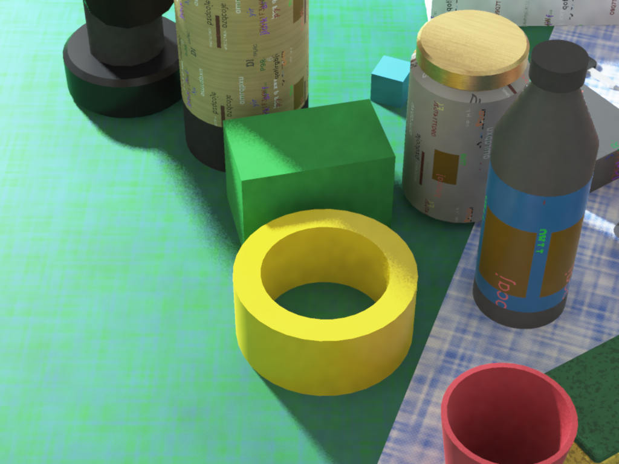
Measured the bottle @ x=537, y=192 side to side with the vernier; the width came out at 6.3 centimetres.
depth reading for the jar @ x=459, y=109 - 84.2 centimetres
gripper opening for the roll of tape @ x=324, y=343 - 11.6 centimetres
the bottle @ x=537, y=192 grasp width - 6.3 centimetres
